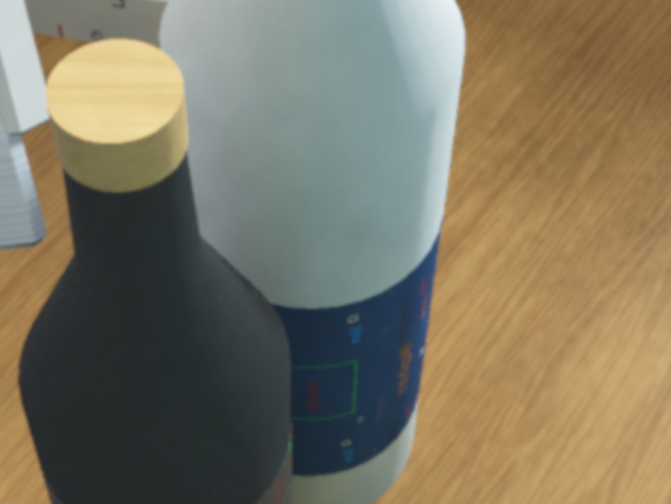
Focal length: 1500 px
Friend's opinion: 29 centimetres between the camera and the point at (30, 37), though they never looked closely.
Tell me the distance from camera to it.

I'd estimate 41.9 centimetres.

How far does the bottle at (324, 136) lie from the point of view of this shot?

Estimated at 40.4 centimetres.

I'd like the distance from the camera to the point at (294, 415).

Depth: 52.4 centimetres.

